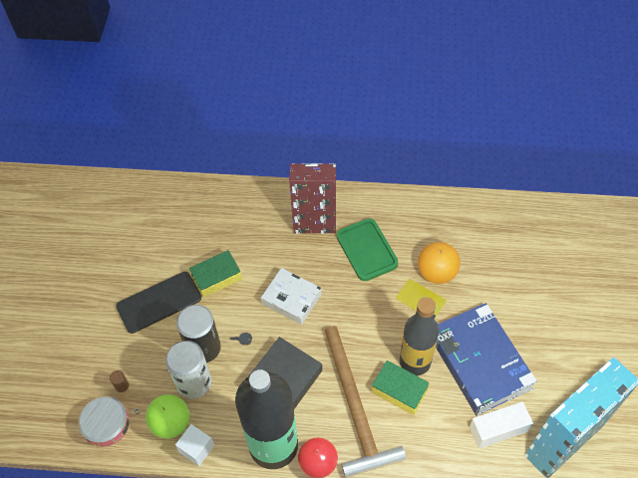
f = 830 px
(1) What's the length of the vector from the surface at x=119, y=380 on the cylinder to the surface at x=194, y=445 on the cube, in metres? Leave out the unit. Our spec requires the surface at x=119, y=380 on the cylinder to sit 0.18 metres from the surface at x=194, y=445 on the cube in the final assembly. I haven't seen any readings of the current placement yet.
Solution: 0.19
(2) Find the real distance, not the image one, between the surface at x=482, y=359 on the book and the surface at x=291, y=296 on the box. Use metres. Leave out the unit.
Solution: 0.38
